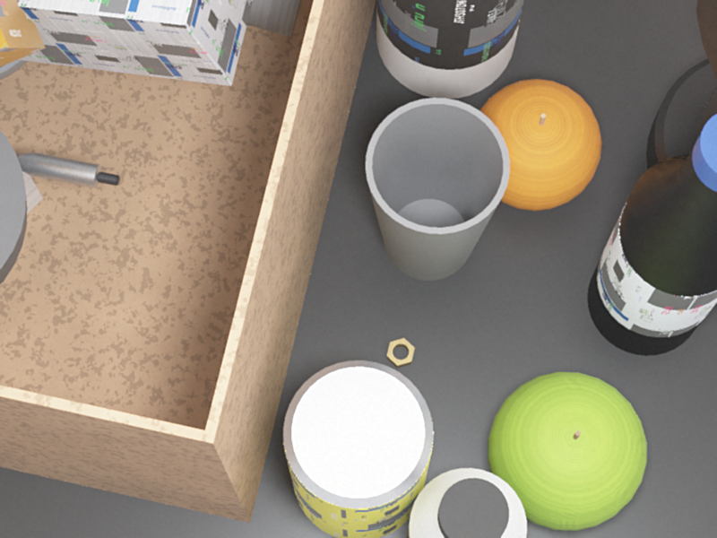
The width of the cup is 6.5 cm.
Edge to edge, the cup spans 6.5 cm.
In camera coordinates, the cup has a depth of 87.8 cm.
